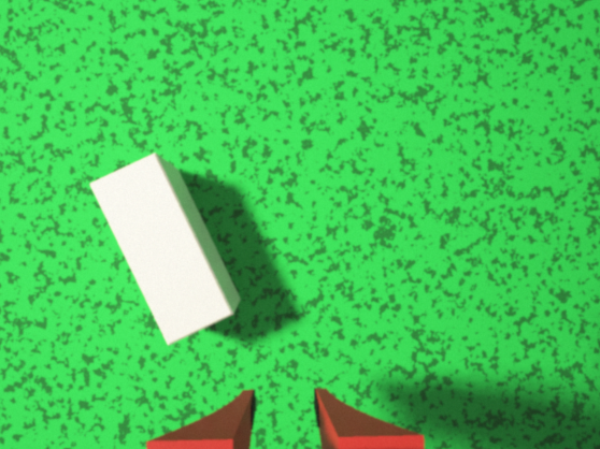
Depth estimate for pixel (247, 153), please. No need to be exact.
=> 23 centimetres
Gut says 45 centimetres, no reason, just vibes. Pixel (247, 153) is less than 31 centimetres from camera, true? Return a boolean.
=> True
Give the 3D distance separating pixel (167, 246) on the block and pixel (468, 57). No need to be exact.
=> 18 centimetres
